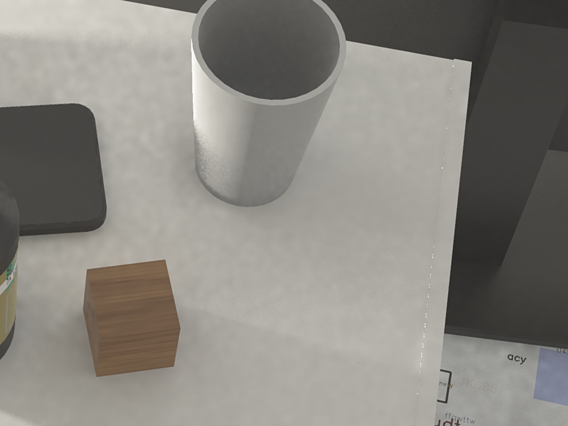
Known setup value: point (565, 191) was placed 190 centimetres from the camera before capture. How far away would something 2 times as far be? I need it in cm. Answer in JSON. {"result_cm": 380}
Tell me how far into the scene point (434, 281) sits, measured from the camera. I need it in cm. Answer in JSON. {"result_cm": 127.9}
